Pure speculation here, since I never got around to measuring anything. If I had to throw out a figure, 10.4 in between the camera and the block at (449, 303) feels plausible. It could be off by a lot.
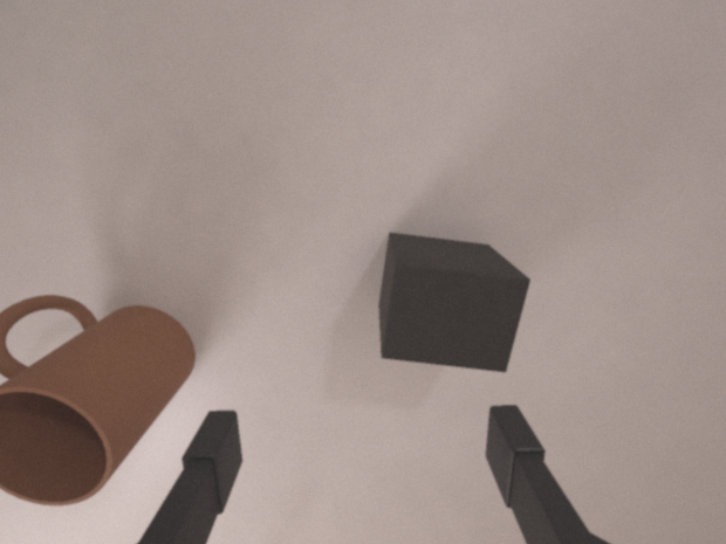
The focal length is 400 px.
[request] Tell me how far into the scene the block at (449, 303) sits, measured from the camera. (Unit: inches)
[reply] 8.7 in
